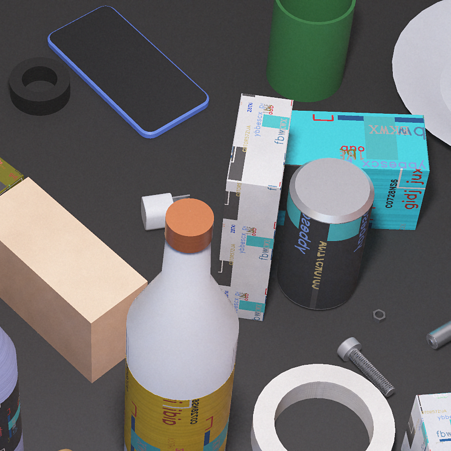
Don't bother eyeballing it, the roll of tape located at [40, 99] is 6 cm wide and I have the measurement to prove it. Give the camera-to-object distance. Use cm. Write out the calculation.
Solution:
True span = 6.0 cm (your figure)
Endpoints: (9, 87), (70, 85)
Span in the image = √((70 - 9)² + (87 - 85)²) = 61 px
Focal length ≈ 1610 px
Depth = focal length × true span / span in the image = 1610 × 6.0 / 61 = 158.4 cm
